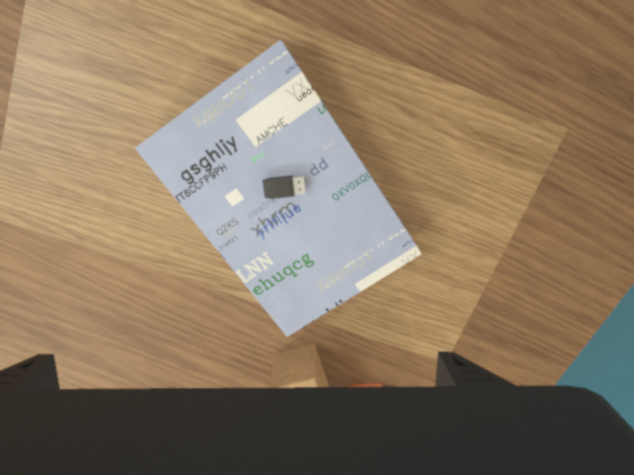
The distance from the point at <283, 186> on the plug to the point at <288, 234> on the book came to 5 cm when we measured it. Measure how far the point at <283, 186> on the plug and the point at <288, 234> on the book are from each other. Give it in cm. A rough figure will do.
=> 5 cm
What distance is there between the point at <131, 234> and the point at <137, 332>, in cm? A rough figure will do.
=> Around 12 cm
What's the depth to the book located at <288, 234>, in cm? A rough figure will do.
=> Around 49 cm
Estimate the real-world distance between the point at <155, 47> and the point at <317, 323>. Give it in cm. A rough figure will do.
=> Around 33 cm
